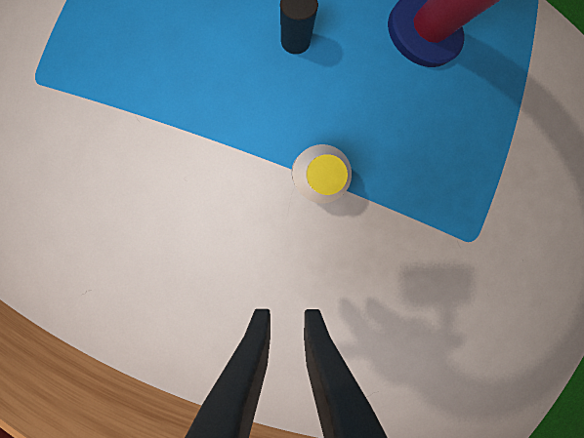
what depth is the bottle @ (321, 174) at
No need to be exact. 9 in
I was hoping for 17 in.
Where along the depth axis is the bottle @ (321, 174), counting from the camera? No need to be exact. 9 in
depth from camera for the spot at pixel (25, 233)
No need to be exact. 13 in
